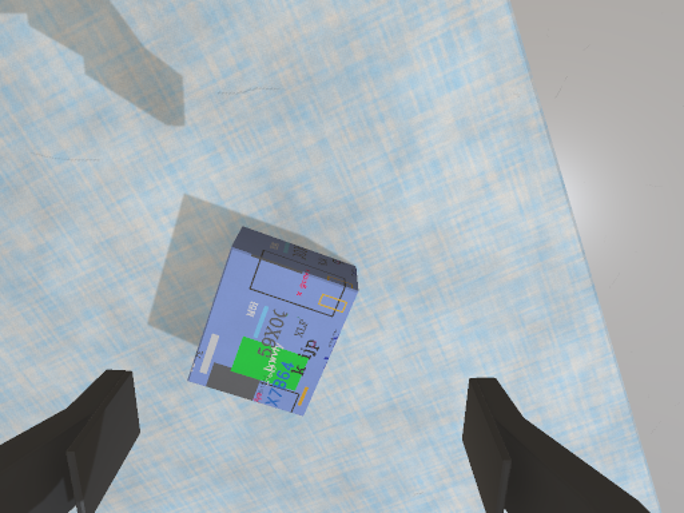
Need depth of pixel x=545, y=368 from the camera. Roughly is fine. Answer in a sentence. The distance between the lens and pixel x=545, y=368 is 28 cm.
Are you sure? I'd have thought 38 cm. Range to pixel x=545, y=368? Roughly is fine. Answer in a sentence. The distance between the lens and pixel x=545, y=368 is 28 cm.
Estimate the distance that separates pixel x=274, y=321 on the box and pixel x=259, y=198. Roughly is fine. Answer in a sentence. Measured point to point, pixel x=274, y=321 on the box and pixel x=259, y=198 are 6 cm apart.
